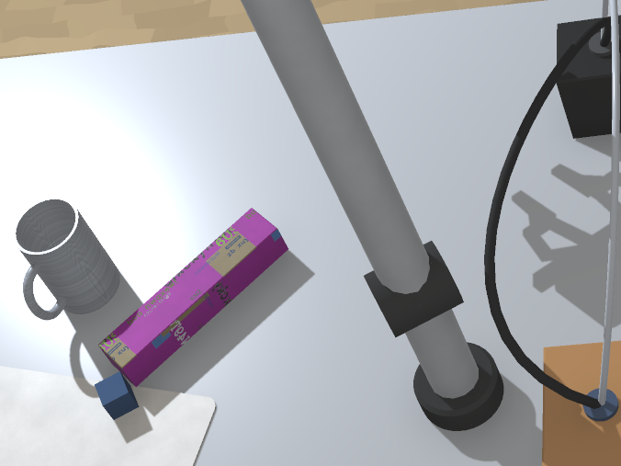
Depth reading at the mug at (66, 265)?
1.81 meters
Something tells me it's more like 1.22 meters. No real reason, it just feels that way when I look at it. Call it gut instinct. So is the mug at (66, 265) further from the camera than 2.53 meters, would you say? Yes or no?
no
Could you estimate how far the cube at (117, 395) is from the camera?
1.77 meters
